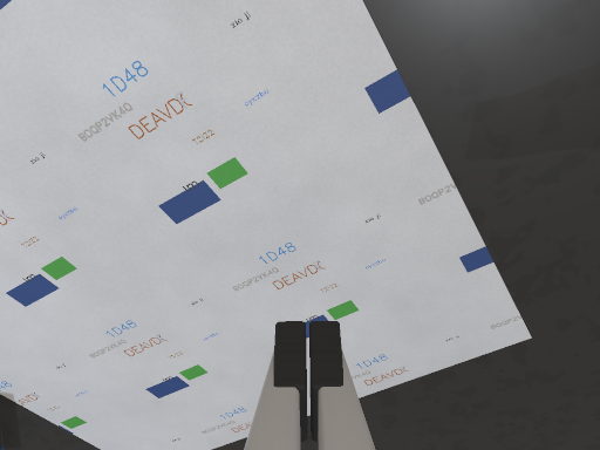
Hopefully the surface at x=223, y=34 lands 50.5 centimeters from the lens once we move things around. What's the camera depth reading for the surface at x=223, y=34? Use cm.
12.1 cm
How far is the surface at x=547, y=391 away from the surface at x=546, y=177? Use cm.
12.3 cm
